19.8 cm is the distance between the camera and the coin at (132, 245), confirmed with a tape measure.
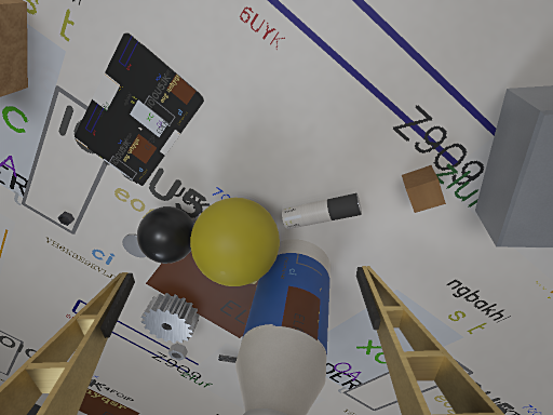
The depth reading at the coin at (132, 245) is 19.8 cm.
